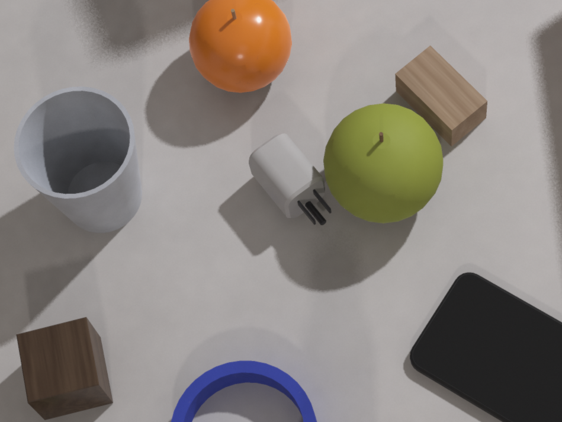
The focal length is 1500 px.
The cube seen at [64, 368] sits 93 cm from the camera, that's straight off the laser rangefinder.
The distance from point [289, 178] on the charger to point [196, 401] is 15.6 cm.
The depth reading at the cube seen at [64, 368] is 93 cm.
